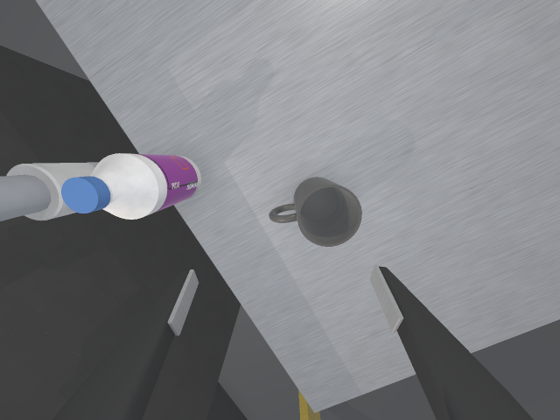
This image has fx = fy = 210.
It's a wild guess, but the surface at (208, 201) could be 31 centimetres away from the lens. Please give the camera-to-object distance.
34.7 centimetres
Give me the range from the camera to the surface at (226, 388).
148.5 centimetres
